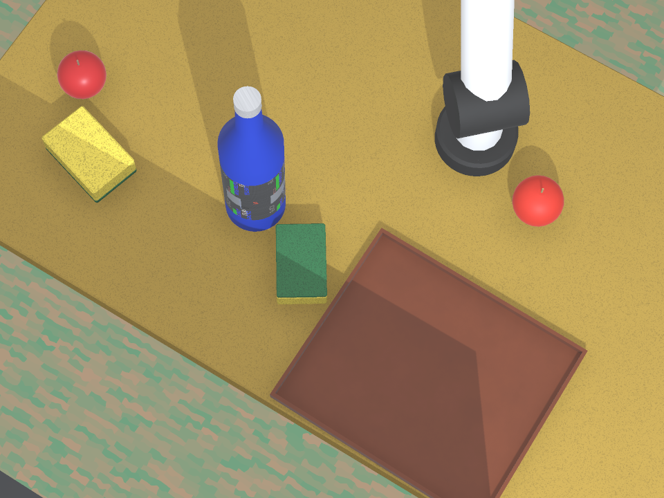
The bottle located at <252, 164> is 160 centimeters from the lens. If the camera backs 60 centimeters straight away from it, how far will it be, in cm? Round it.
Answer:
Going by the figure you gave, it's 220 centimeters.
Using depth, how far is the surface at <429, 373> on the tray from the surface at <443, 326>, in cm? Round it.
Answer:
It comes to 6 centimeters.
